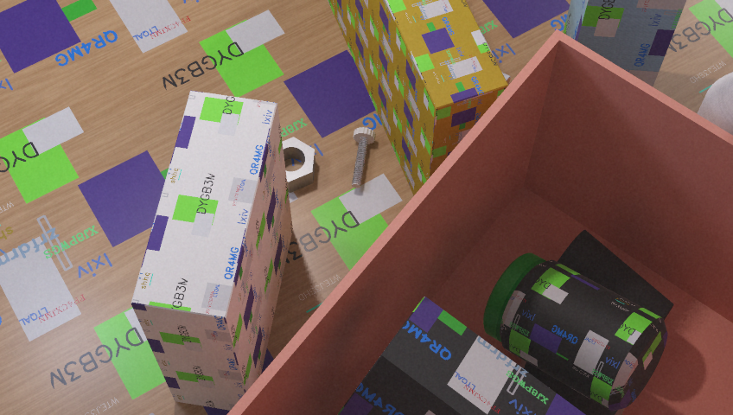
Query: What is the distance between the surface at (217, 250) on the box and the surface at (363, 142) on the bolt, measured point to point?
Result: 28.6 centimeters
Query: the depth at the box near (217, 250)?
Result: 78.9 centimeters
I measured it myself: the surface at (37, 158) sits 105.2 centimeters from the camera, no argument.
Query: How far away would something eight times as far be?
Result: 841.6 centimeters
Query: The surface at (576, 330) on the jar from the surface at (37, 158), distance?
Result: 49.8 centimeters
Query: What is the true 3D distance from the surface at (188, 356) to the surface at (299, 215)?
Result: 21.6 centimeters
